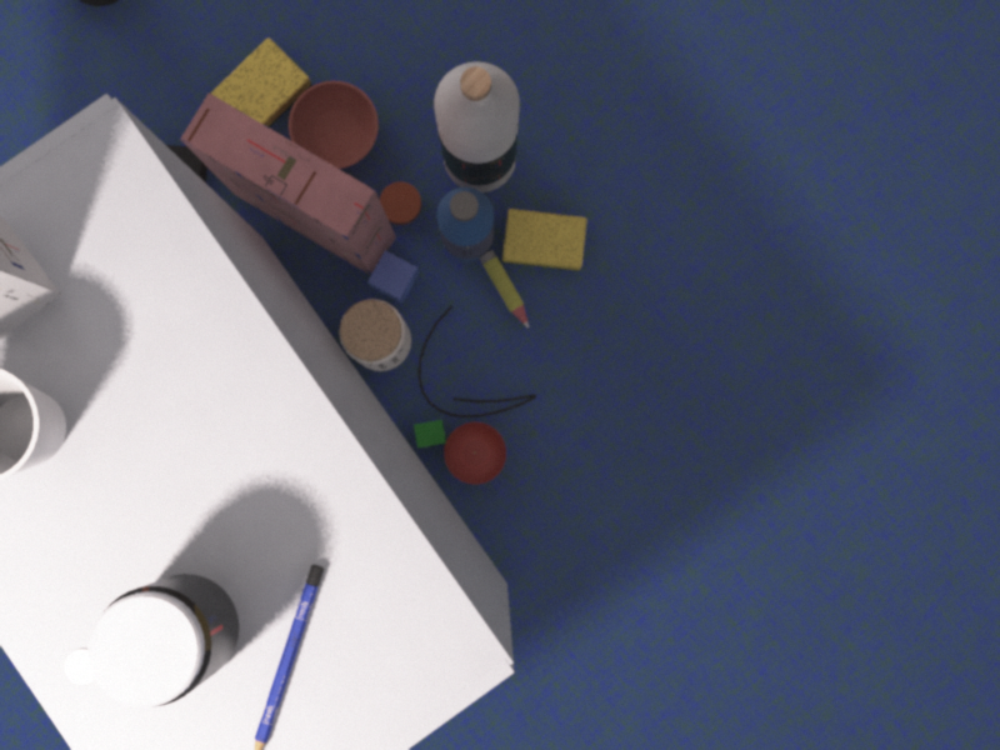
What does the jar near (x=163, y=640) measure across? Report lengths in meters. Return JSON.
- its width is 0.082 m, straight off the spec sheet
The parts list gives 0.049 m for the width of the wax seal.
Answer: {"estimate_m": 0.082}
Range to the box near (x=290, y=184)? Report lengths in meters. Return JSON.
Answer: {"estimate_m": 1.4}
